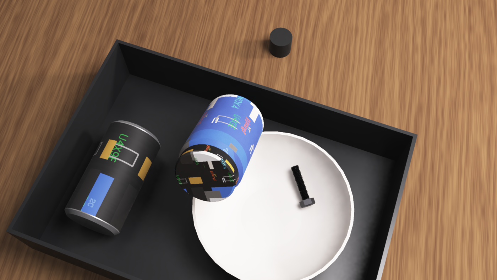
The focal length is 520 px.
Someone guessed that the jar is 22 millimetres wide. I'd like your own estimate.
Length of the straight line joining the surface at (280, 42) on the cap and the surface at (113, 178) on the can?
I get 288 millimetres.

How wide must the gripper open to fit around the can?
The can: about 64 millimetres.

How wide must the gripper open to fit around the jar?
Roughly 64 millimetres.

